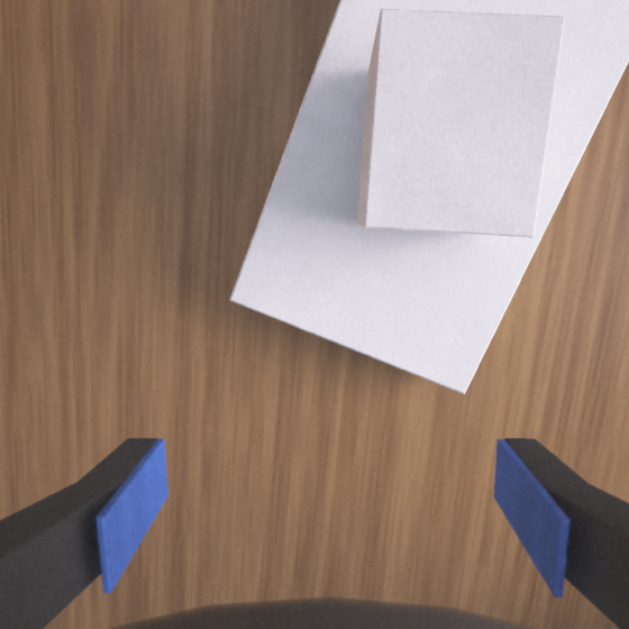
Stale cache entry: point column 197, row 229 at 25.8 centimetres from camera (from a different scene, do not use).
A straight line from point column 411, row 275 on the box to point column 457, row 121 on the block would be 7.1 centimetres long.
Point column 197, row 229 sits 21.8 centimetres from the camera.
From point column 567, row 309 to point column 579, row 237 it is 3.1 centimetres.
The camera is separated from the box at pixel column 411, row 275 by 19 centimetres.
